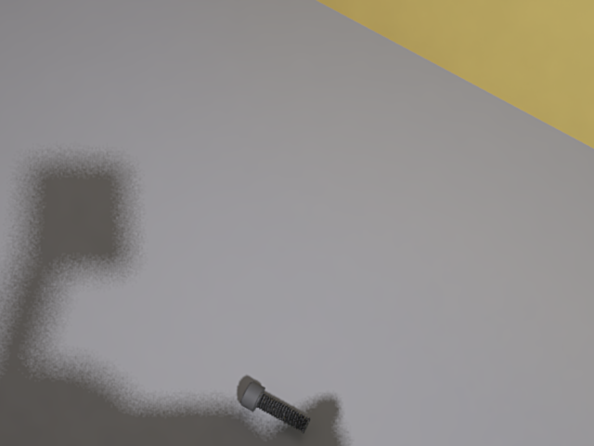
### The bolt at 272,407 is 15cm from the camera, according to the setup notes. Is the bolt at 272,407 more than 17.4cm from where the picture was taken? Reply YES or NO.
NO

